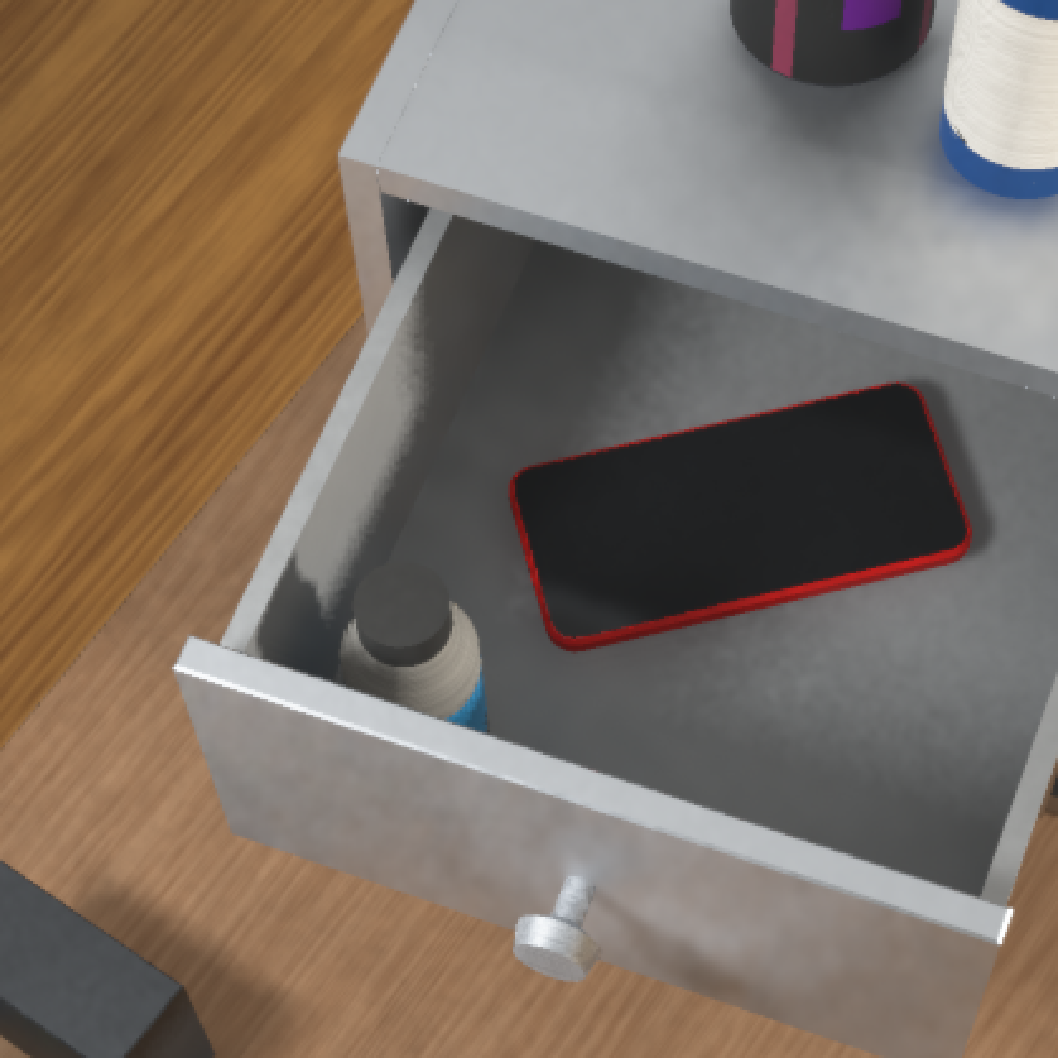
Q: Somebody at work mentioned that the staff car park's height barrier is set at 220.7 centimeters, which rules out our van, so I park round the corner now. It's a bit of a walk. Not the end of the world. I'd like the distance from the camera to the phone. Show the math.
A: True span ≈ 15.3 cm
Endpoints: (529, 564), (947, 465)
Apparent span = √((947 - 529)² + (564 - 465)²) = 430 px
Focal length ≈ 2640 px
Depth = focal length × true span / apparent span = 2640 × 15.3 / 430 = 93.9 cm
